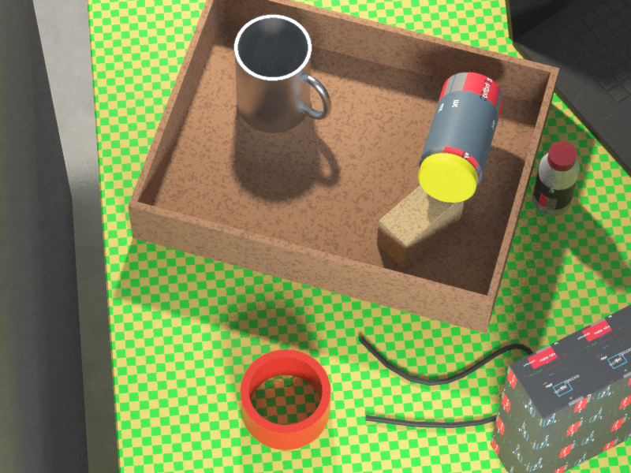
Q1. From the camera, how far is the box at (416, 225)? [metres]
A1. 2.22

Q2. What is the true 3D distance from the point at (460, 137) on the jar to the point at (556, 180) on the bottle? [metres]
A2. 0.12

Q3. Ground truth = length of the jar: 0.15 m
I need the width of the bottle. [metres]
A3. 0.04

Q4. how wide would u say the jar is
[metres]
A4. 0.07

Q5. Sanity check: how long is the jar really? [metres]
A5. 0.15

